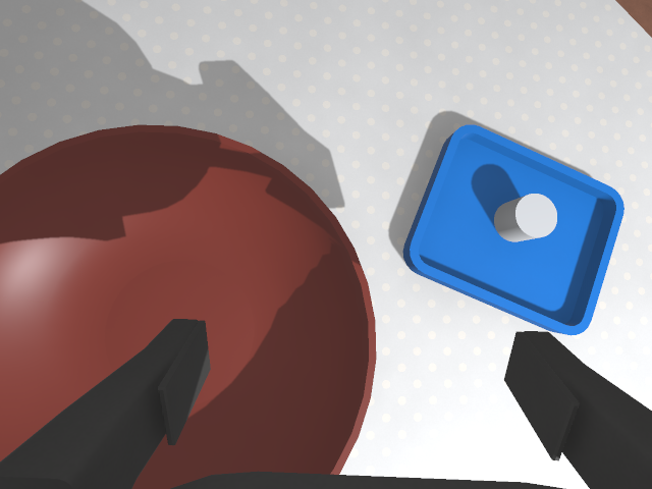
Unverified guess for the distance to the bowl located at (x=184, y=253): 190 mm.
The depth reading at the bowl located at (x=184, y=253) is 182 mm.
